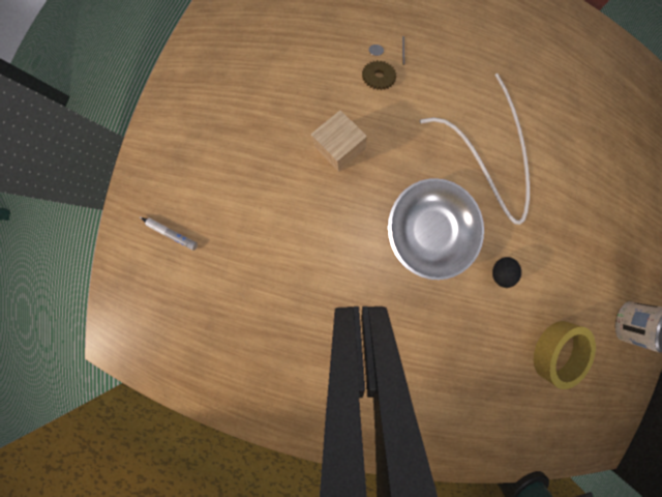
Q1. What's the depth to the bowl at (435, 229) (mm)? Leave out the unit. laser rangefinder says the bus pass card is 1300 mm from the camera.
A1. 389

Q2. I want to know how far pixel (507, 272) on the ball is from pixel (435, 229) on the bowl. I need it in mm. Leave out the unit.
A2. 113

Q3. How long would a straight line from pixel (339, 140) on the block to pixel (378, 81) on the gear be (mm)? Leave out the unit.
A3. 131

